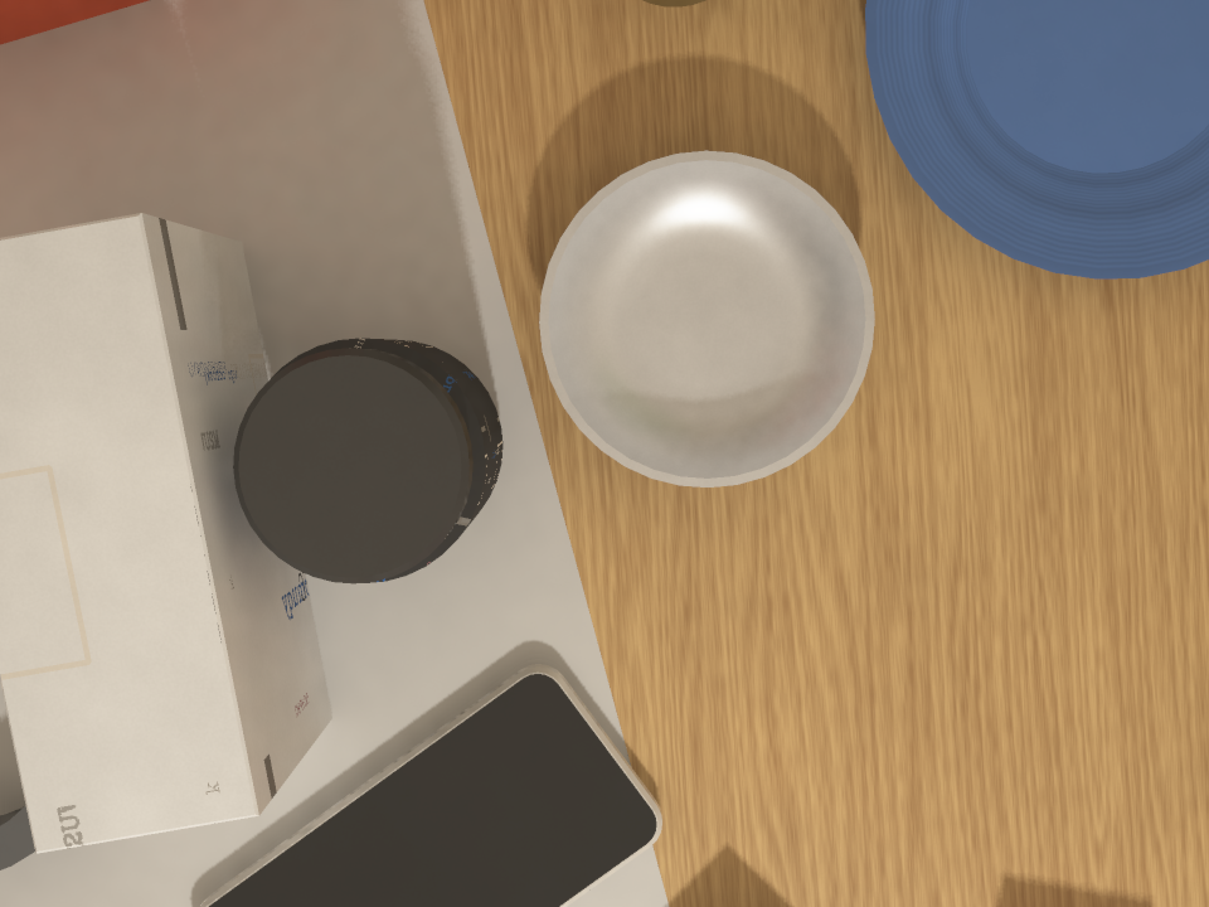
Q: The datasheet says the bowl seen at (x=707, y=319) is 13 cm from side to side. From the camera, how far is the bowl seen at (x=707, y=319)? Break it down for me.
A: Physical size ≈ 13.0 cm (from the question)
Endpoints: (588, 437), (825, 200)
Size in pixels = √((825 − 588)² + (437 − 200)²) = 335 px
Focal length ≈ 1440 px
Depth = focal length × physical size / size in pixels = 1440 × 13.0 / 335 = 55.9 cm
